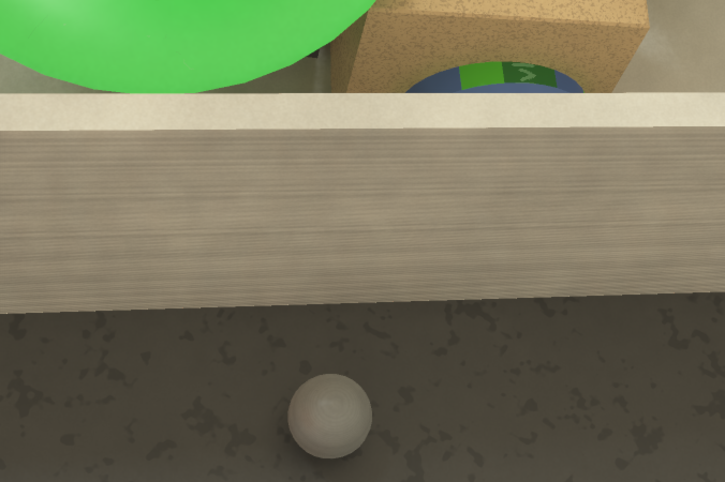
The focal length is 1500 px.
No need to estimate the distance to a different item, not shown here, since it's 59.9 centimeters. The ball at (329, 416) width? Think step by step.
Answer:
Depth ≈ 44.3 cm
Endpoints: (287, 416), (371, 416)
Apparent size = 371 - 287 = 84 px
Real size = depth · apparent size / focal length = 44.3 · 84 / 1500 = 2.5 cm
